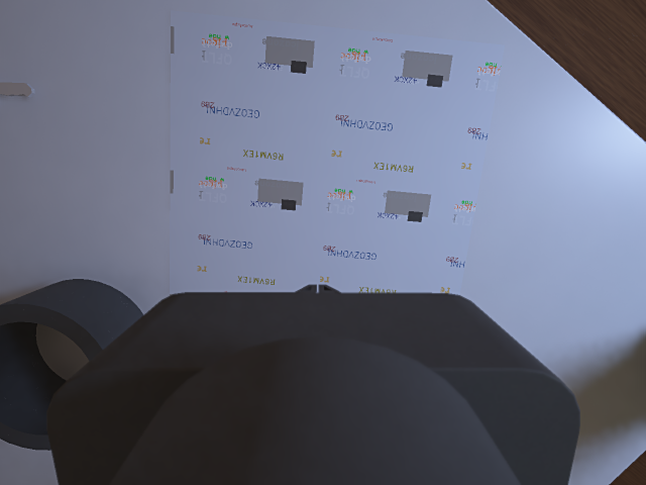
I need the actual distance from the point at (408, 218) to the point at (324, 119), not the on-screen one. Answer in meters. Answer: Around 0.088 metres.
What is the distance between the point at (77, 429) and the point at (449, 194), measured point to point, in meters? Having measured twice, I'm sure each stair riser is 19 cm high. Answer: Close to 0.224 metres.
